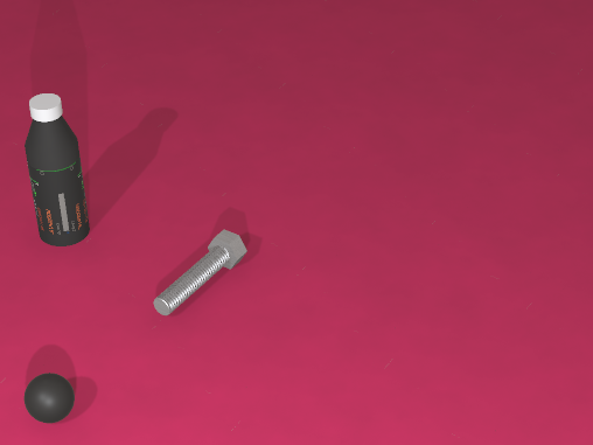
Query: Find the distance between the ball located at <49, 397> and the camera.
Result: About 45.5 inches.
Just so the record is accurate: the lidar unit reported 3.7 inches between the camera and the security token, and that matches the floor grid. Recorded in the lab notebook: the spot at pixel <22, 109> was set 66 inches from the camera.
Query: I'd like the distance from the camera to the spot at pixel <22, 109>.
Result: 66 inches.
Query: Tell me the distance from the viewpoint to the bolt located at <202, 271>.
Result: About 54.4 inches.
